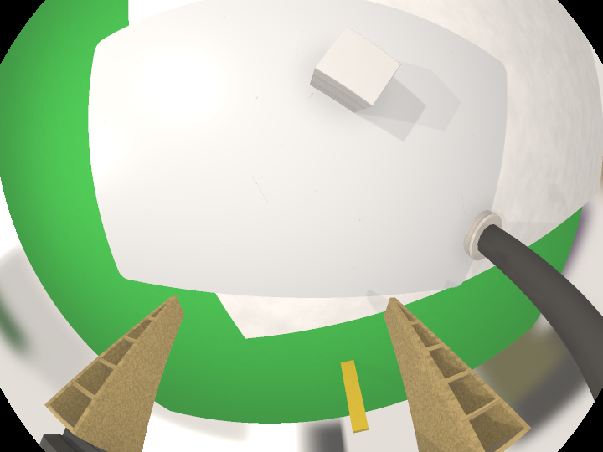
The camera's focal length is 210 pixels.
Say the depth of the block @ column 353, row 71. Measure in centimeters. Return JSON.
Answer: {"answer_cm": 14}
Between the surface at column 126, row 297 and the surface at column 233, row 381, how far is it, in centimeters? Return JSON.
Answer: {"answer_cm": 153}
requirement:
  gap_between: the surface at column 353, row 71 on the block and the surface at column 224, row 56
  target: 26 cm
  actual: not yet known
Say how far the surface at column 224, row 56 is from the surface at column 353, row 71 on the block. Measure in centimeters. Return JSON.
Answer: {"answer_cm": 15}
